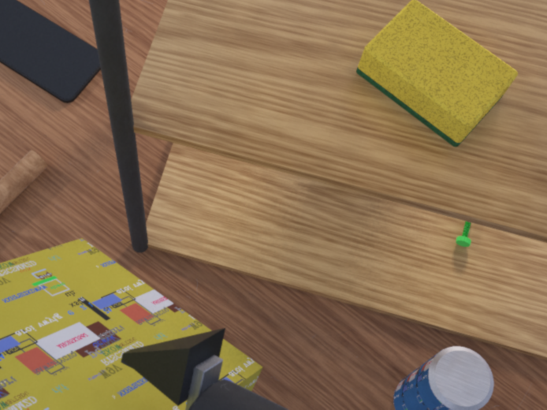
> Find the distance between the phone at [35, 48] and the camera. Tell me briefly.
Looks like 95 cm.
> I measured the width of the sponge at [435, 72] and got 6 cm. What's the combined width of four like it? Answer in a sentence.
That comes to 24 cm.
